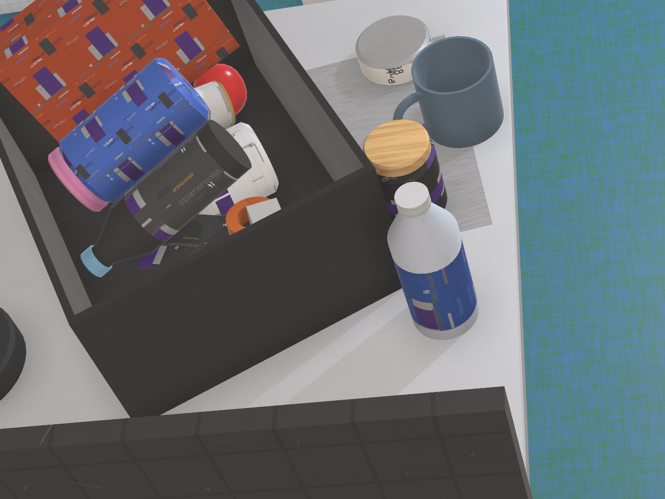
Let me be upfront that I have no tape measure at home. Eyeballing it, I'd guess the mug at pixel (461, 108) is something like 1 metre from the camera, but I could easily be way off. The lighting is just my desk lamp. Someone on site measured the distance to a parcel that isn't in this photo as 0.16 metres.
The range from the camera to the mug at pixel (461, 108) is 1.37 metres.
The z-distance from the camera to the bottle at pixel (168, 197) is 1.26 metres.
